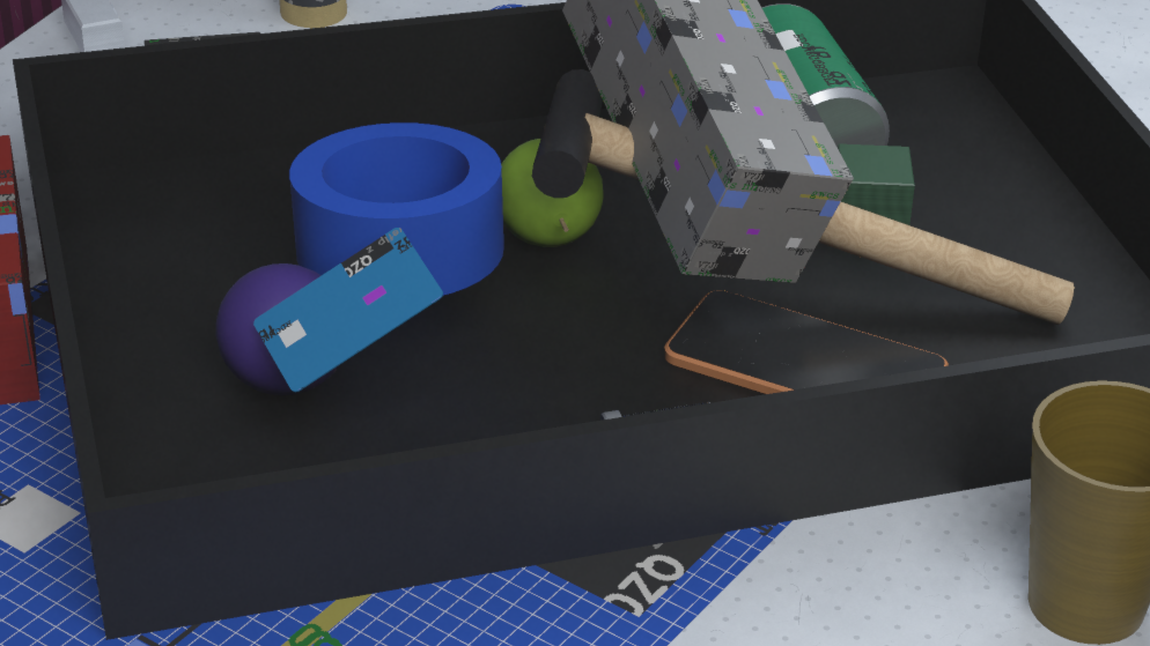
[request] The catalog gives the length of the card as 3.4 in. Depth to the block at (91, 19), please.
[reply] 56.7 in
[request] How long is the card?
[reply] 3.4 in
